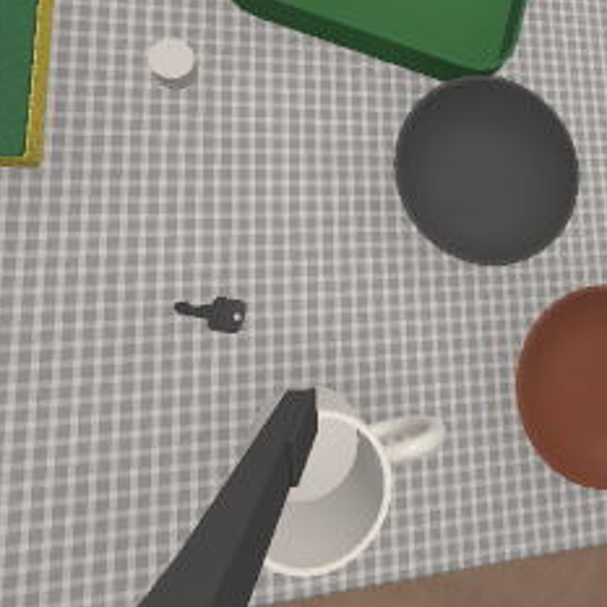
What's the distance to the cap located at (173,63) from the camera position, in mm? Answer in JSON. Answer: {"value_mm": 372}
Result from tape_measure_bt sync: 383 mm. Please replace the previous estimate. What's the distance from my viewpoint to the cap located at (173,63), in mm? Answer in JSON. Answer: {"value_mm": 383}
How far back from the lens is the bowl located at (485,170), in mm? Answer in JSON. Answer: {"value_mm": 403}
